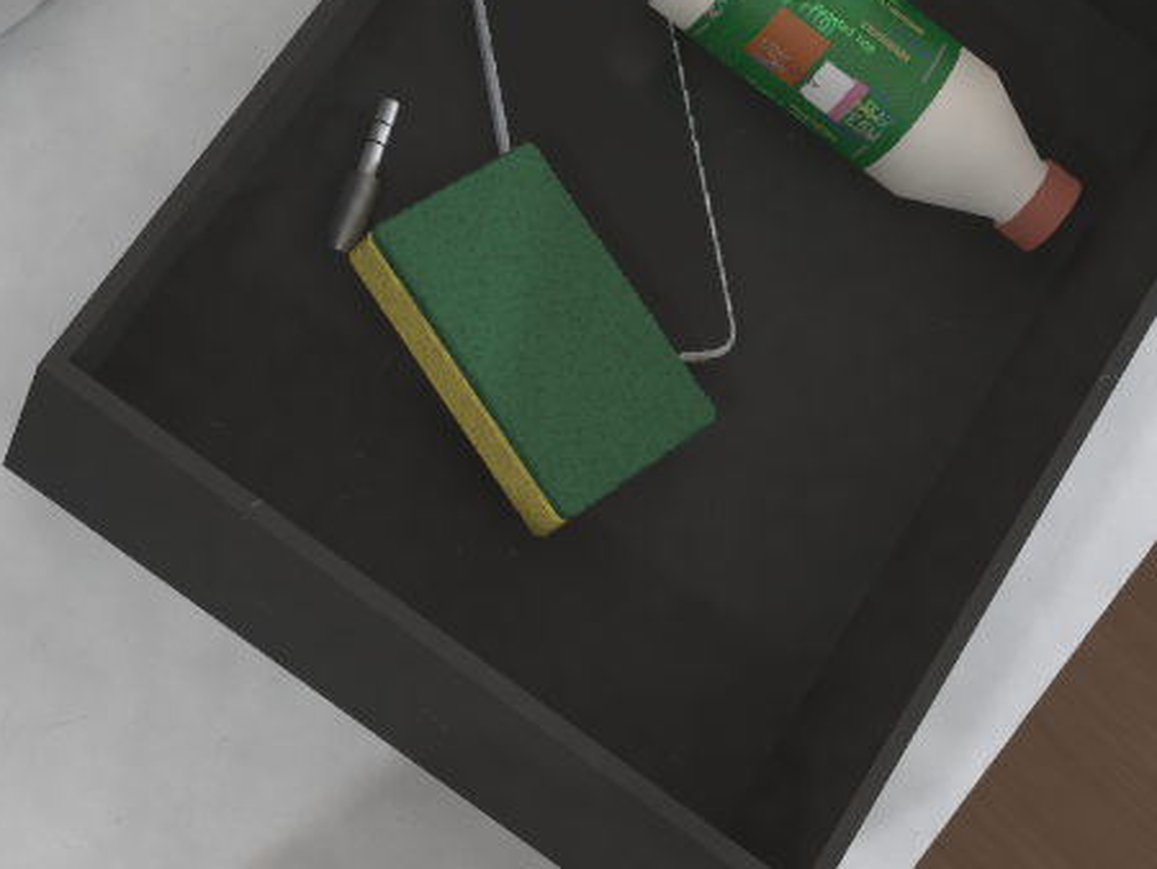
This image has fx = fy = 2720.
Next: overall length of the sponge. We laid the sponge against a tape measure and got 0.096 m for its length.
0.096 m
